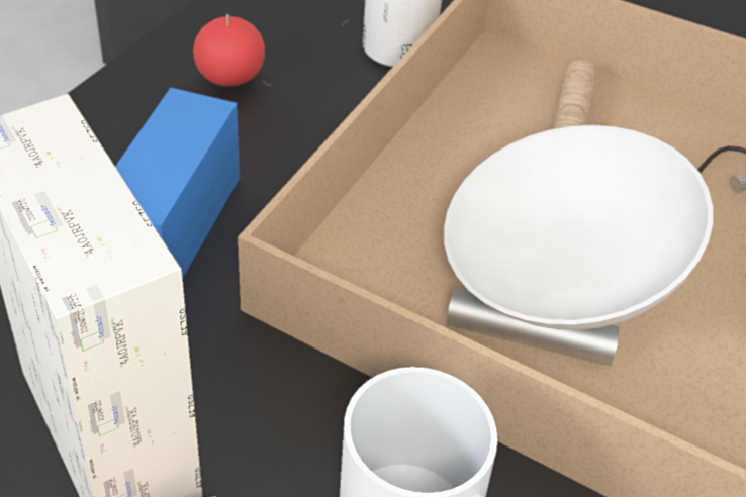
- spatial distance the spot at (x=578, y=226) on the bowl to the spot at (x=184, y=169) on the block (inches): 11
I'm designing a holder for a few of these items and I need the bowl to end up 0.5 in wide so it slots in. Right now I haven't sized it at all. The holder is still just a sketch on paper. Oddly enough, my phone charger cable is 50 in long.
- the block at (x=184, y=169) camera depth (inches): 30.1
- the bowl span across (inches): 6.7
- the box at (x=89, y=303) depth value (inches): 19.5
